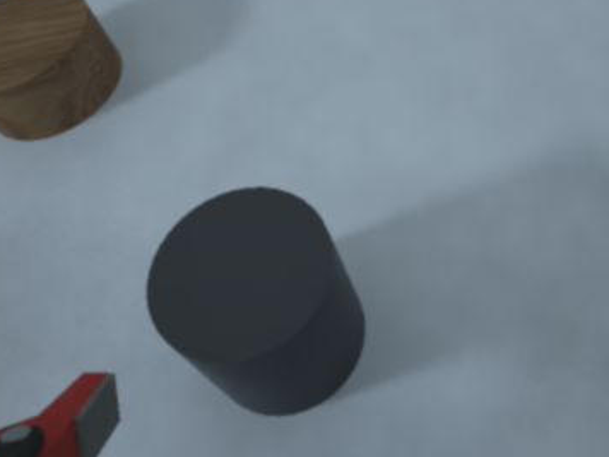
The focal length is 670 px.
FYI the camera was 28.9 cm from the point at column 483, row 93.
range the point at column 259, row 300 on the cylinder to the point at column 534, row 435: 9.8 cm.
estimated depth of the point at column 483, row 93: 28.9 cm.
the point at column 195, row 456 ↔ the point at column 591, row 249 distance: 15.8 cm.
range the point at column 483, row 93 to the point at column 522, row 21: 4.8 cm.
